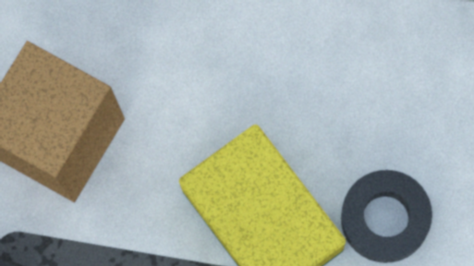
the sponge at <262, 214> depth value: 40.5in.
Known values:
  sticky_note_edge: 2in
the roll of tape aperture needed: 2.5in.
